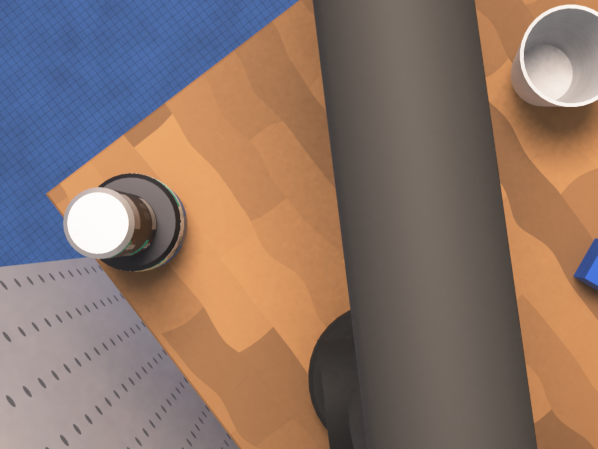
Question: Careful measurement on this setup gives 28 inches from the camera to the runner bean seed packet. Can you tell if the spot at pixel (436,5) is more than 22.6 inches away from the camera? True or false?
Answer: false

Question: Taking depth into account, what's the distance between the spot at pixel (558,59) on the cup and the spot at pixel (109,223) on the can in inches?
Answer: Around 18 inches.

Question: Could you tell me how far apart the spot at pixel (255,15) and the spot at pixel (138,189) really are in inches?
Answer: Looks like 41.9 inches.

